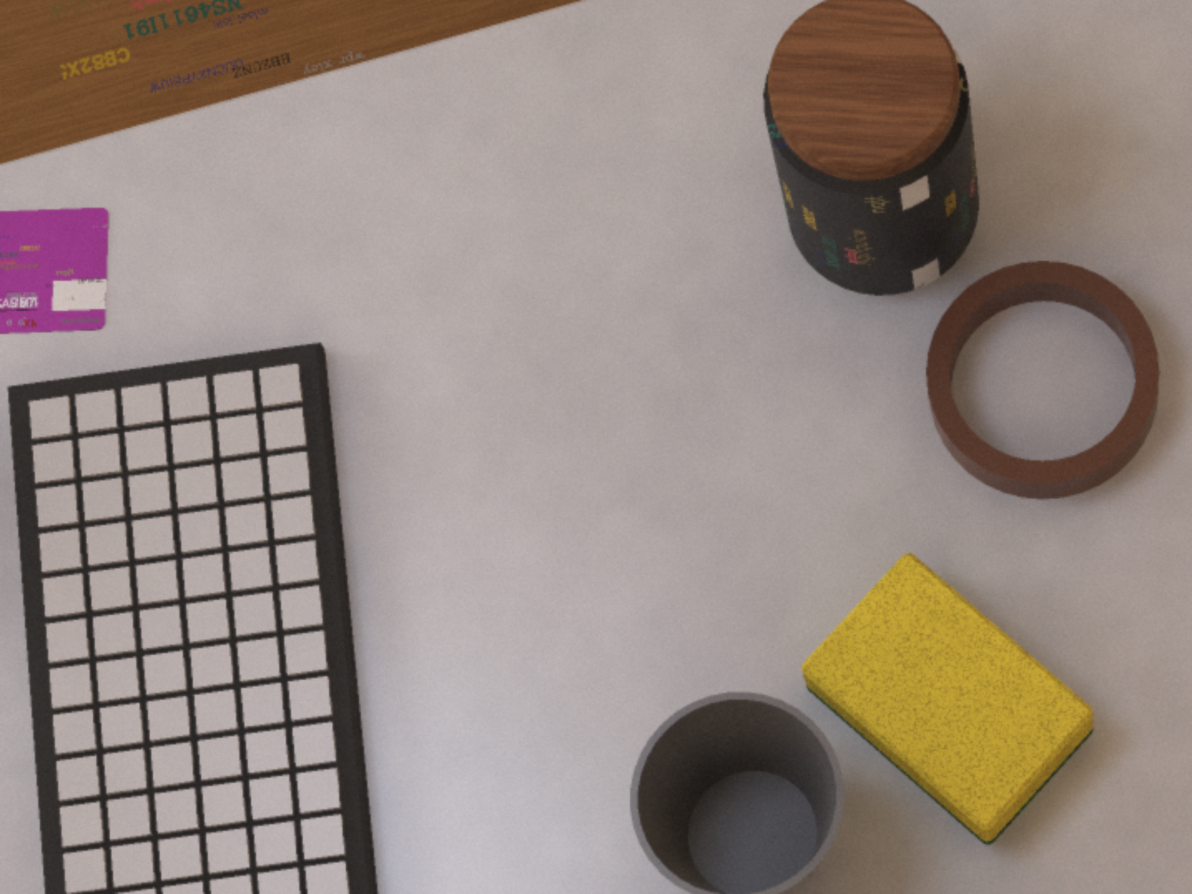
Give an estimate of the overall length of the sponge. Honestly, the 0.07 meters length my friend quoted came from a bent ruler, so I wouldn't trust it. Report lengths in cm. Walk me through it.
Distance from the camera ≈ 172.7 cm
Edges: (850, 611), (1046, 783)
Size in the image = √((1046 − 850)² + (783 − 611)²) = 261 px
Focal length ≈ 4370 px
True size = distance from the camera × size in the image ÷ focal length = 172.7 × 261 ÷ 4370 = 10.3 cm
